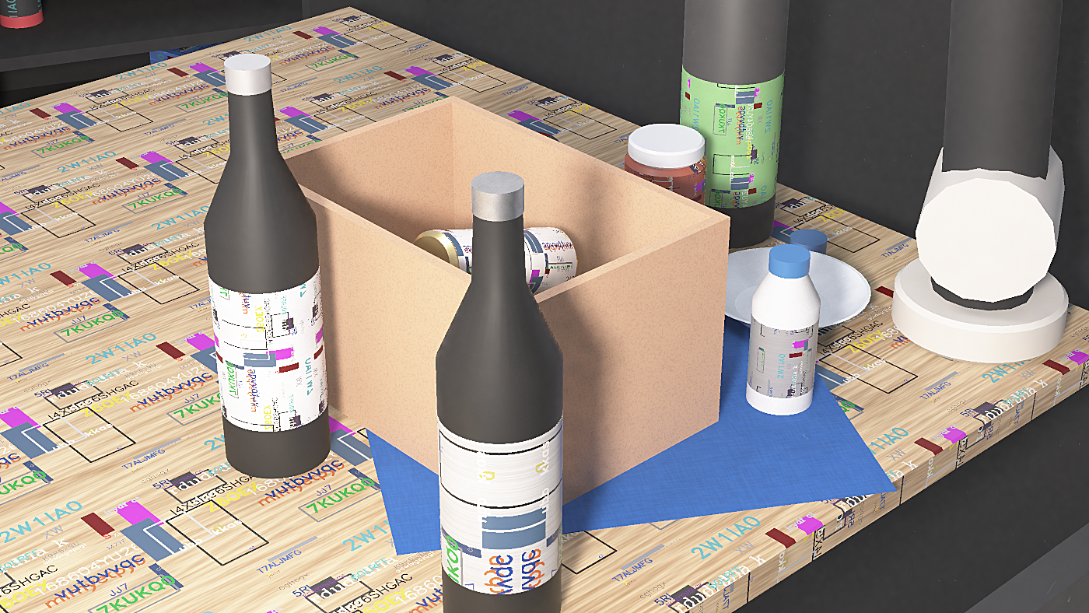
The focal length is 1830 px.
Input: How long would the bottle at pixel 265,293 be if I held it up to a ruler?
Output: 31 cm
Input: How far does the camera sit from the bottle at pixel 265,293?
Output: 123 cm
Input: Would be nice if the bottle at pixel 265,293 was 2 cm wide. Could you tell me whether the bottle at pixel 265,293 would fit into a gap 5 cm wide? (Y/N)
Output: N
